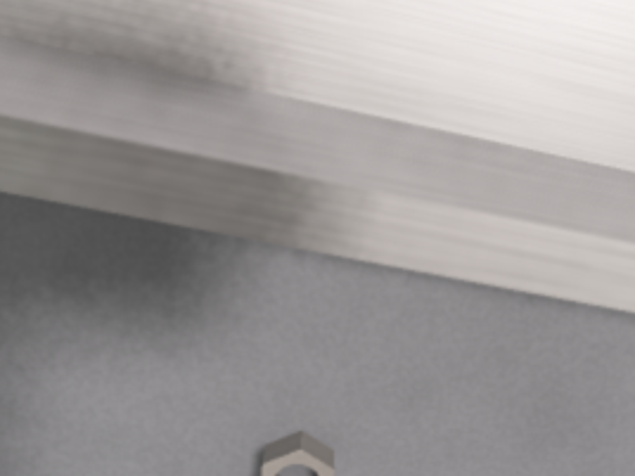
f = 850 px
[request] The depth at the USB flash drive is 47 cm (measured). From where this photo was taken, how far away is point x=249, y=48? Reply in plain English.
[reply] The camera depth at point x=249, y=48 is 9.7 cm.
